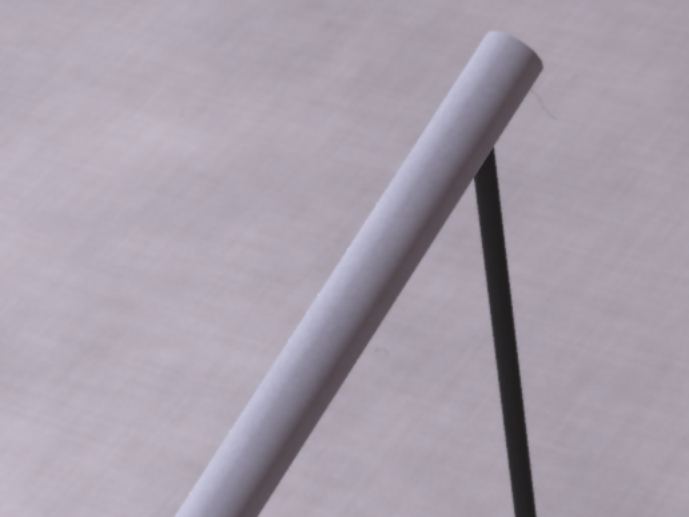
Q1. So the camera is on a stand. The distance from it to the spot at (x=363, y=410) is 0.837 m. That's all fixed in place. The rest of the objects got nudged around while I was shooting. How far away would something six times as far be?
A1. 5.022 m

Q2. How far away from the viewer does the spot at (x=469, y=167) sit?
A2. 0.364 m

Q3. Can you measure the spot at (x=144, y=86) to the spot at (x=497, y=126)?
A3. 0.603 m

